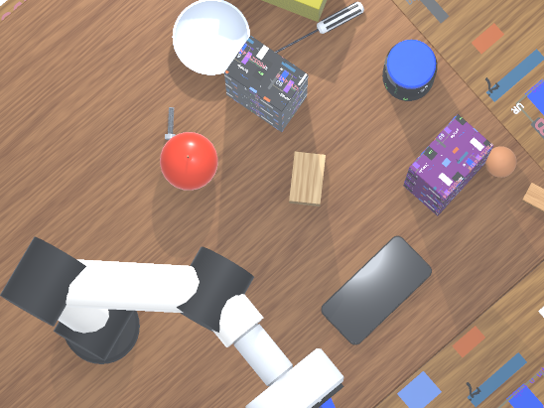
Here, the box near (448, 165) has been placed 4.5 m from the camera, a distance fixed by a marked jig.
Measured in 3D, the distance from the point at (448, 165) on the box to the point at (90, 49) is 0.7 m.
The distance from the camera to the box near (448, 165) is 4.5 m.
